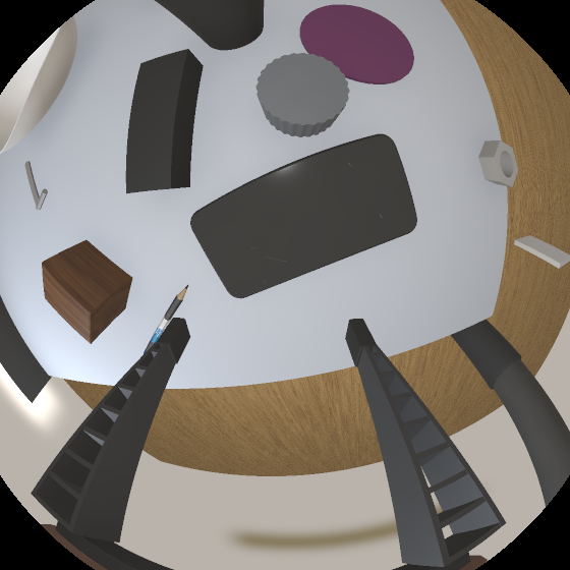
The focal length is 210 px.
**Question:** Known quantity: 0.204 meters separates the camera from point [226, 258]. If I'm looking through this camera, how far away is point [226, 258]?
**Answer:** 0.204 meters

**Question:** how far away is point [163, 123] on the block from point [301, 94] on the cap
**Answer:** 0.114 meters

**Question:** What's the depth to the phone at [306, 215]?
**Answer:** 0.184 meters

